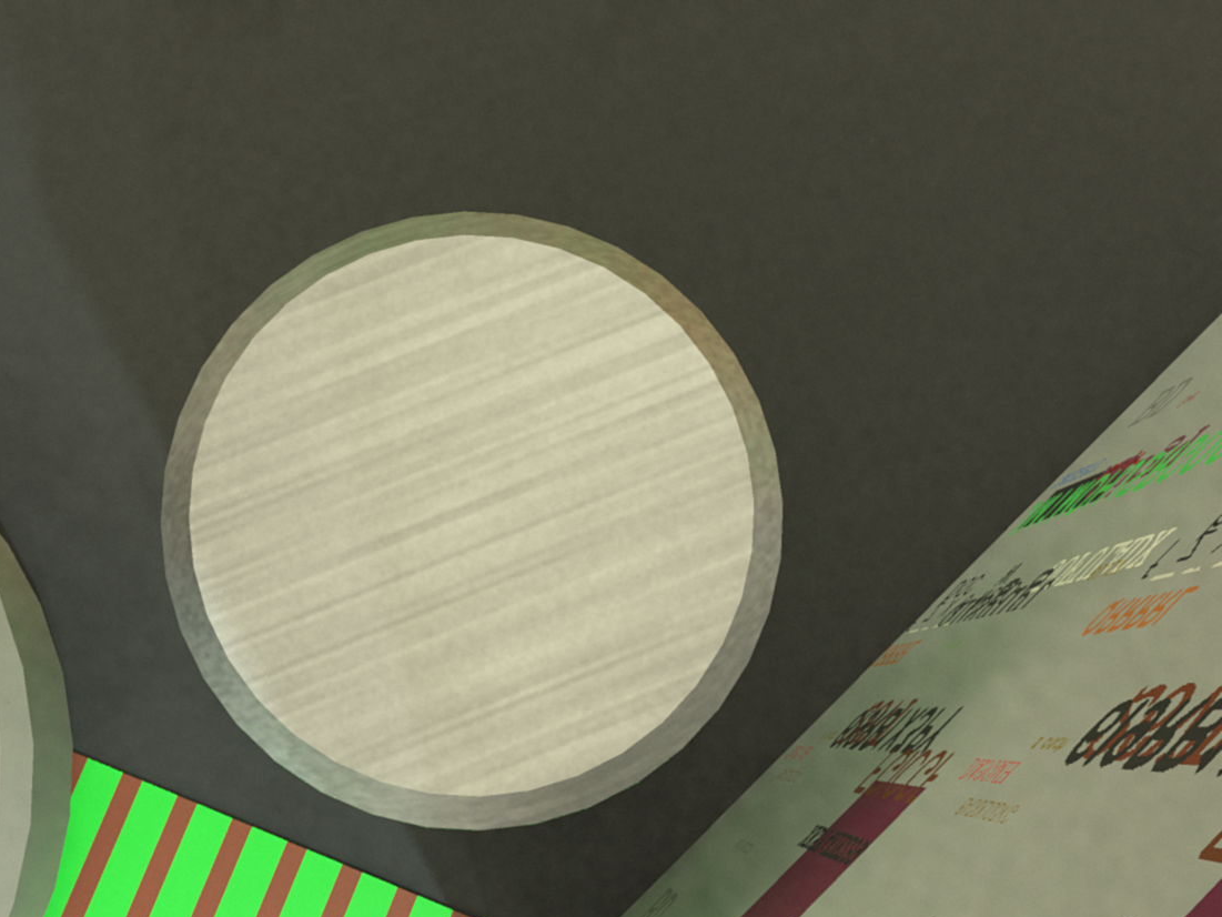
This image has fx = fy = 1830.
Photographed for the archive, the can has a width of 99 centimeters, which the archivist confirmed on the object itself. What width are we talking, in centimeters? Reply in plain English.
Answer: That 99 centimeters doesn't fit this picture. I'd estimate 7.3 centimeters.
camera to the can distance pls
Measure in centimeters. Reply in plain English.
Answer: The camera is 21.4 centimeters from the can.
